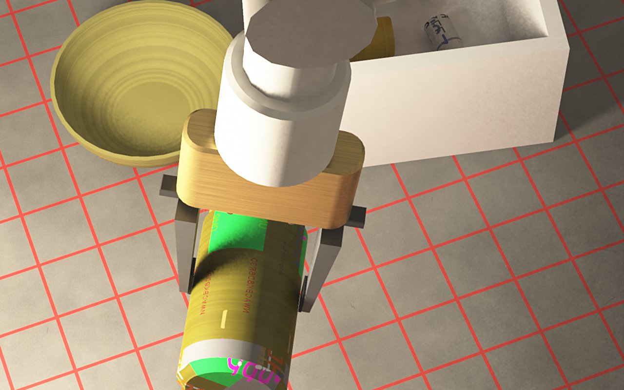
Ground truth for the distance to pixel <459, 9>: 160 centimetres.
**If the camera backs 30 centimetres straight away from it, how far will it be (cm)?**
190 centimetres

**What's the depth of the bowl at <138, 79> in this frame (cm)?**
156.6 centimetres

